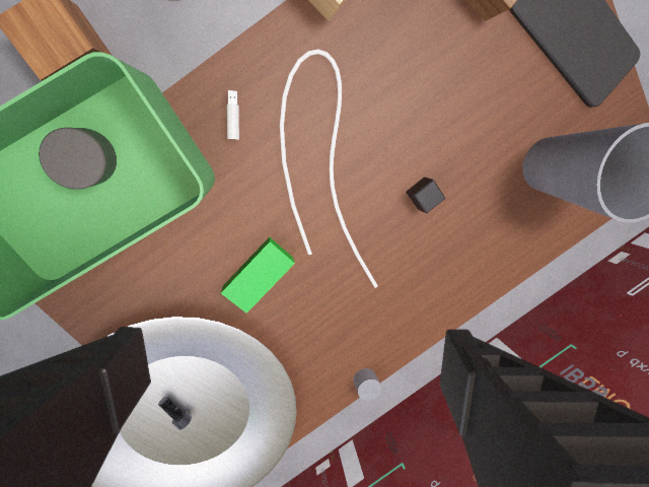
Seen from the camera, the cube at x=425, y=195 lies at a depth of 40cm.
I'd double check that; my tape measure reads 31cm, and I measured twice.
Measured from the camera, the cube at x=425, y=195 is 31cm away.
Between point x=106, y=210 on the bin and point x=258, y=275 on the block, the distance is 12cm.
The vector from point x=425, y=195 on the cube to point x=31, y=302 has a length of 28cm.
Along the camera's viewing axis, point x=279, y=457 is 36cm out.
